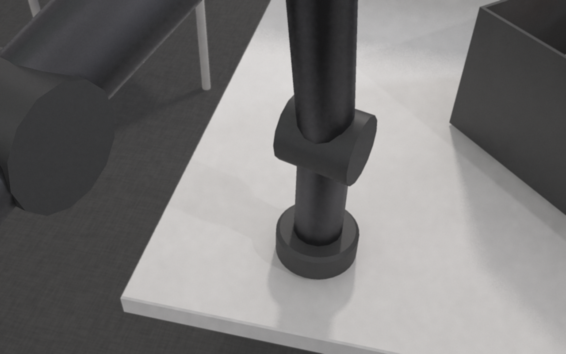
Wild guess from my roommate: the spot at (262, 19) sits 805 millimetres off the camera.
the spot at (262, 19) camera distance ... 1018 millimetres
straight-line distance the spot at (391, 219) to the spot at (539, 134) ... 193 millimetres
